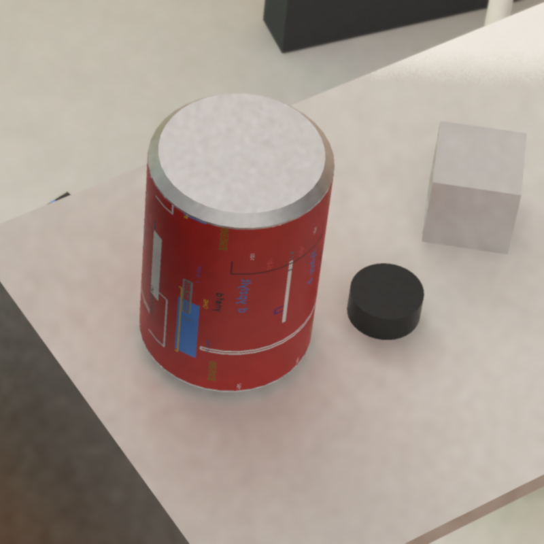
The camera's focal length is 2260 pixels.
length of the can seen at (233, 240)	126 mm
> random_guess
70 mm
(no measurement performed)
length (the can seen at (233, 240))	126 mm
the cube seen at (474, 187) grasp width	40 mm
